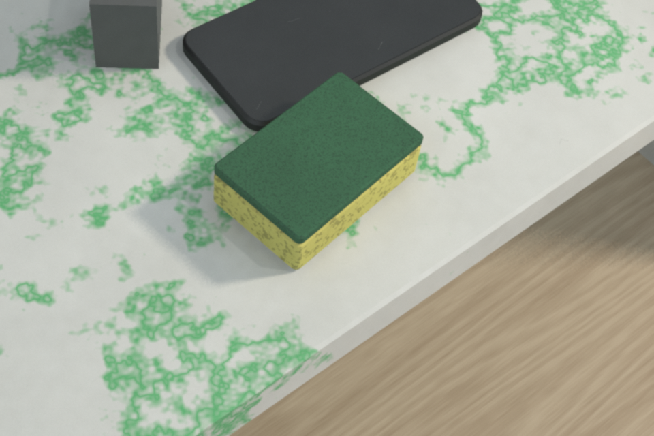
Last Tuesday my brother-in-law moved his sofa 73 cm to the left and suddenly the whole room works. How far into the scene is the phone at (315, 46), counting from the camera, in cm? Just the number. 61.6
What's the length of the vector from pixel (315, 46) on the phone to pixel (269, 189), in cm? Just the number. 11.6
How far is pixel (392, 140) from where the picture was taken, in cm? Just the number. 55.7
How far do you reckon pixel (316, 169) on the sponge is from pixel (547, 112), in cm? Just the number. 14.7
